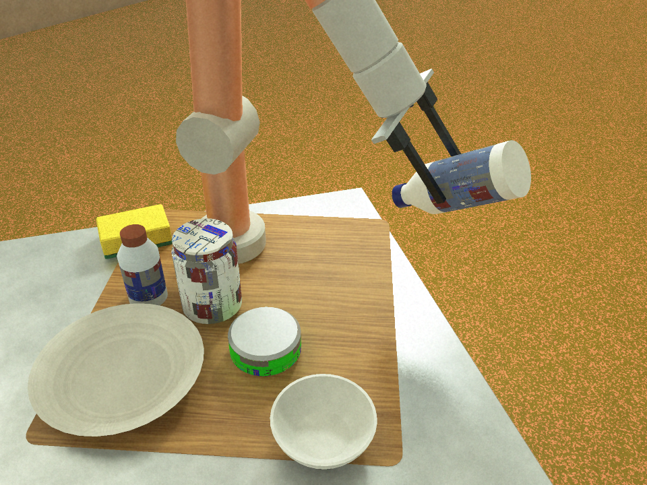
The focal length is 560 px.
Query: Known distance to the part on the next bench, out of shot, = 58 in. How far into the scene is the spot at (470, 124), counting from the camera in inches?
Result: 99
